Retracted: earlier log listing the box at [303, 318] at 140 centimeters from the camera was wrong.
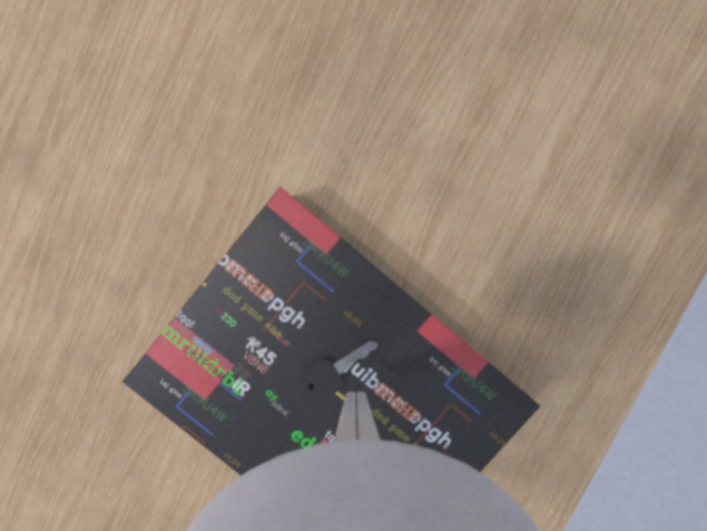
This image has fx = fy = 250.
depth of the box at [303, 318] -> 15.4 centimeters
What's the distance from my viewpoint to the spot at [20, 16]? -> 17.1 centimeters
